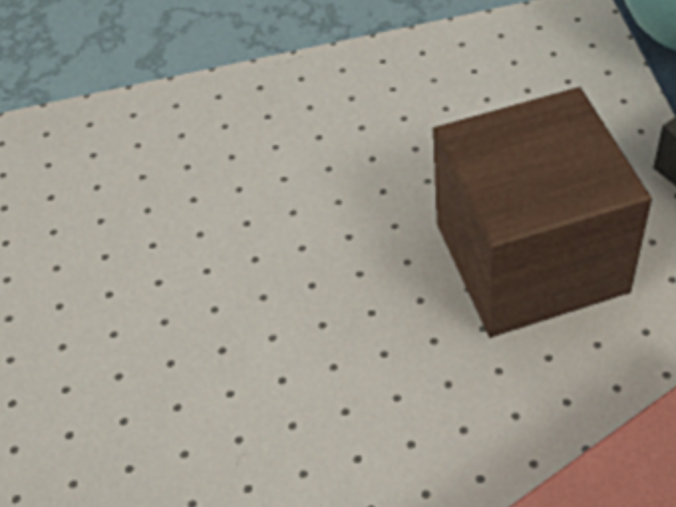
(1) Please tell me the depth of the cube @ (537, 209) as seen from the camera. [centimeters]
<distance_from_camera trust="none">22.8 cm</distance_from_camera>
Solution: 25.1cm
